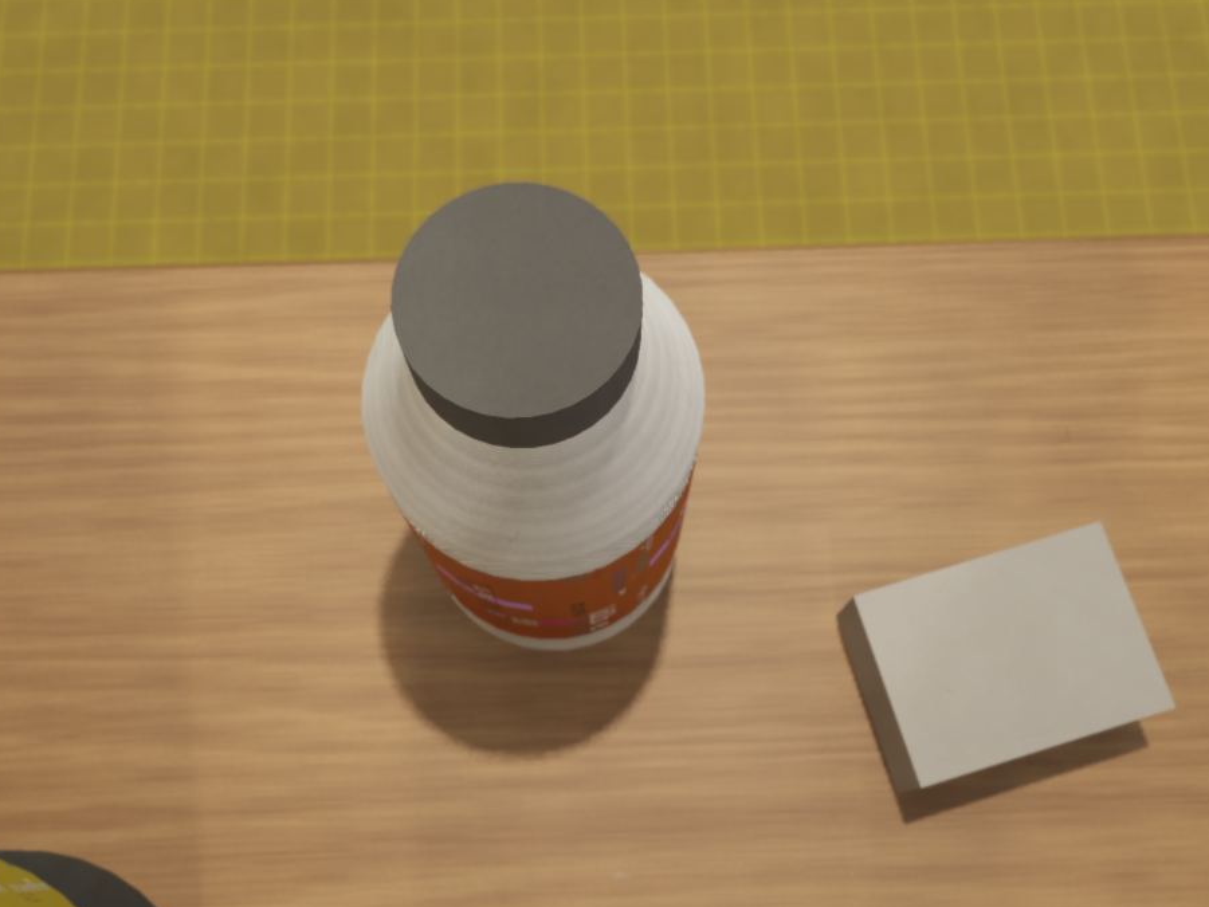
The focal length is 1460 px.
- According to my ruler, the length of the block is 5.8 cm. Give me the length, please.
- 5.8 cm.
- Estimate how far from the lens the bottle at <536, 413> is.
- 19 cm.
